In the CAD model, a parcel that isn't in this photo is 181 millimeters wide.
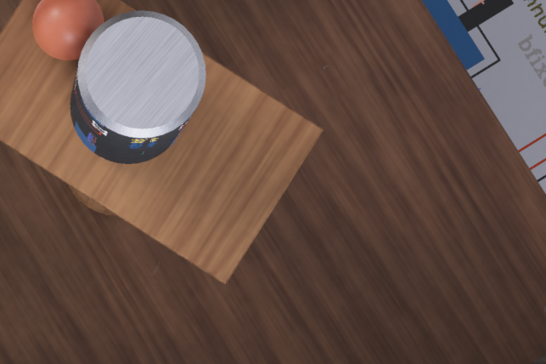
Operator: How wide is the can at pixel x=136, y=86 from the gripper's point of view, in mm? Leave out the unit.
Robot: 65
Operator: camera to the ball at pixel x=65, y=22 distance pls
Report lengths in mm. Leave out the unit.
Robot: 1118
